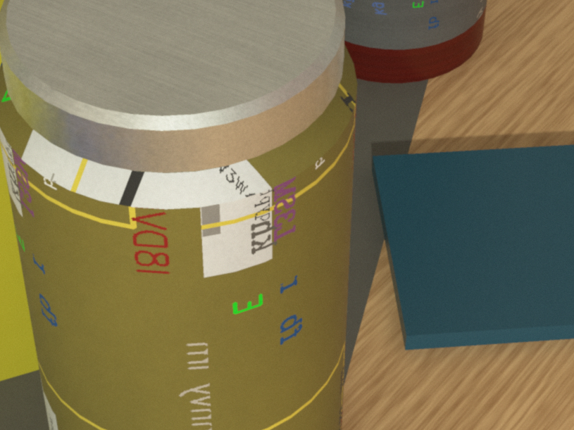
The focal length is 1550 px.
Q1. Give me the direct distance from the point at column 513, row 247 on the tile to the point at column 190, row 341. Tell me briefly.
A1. Straight line: 164 millimetres.

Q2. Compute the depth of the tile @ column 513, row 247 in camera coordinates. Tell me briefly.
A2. Maybe 472 millimetres.

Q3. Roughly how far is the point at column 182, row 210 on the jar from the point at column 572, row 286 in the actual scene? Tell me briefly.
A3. Looks like 187 millimetres.

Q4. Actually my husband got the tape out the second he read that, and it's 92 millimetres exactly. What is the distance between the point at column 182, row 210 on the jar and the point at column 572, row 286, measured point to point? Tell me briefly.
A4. That's given as 92 millimetres.

